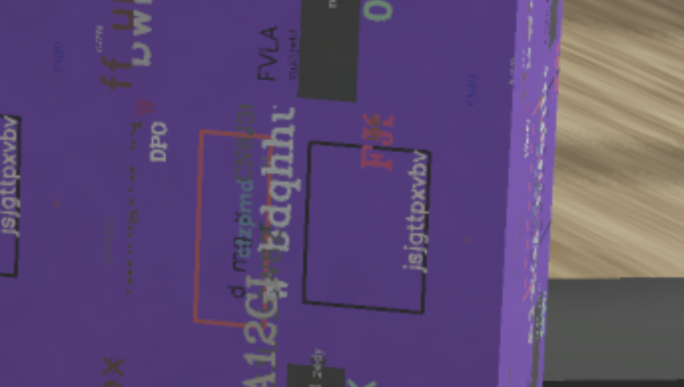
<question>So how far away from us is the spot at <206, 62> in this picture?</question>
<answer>roughly 78.6 centimeters</answer>
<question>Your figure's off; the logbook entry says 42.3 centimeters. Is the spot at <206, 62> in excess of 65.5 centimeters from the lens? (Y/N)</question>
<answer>N</answer>
